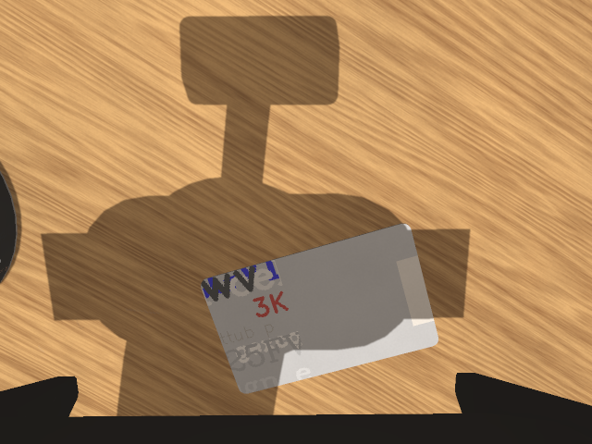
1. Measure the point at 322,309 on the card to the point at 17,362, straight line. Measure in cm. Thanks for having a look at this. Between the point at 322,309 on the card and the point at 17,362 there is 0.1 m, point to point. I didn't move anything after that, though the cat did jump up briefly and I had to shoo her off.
10 cm.
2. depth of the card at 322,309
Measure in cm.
About 14.6 cm.
